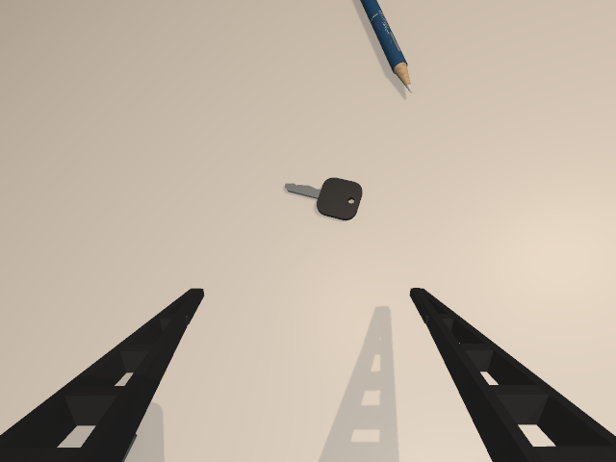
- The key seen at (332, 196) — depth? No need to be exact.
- 20 cm.
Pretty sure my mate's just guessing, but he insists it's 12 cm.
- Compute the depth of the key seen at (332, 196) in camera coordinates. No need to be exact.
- I'd say 20 cm.
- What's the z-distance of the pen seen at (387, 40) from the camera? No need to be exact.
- About 22 cm from the camera.
